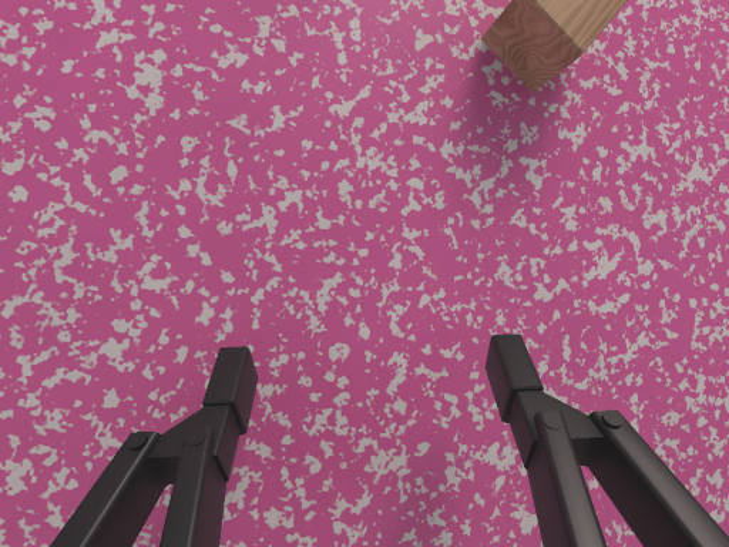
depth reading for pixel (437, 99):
16.9cm
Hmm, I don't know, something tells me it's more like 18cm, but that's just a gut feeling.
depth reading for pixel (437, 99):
16.9cm
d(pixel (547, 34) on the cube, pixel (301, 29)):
8.9cm
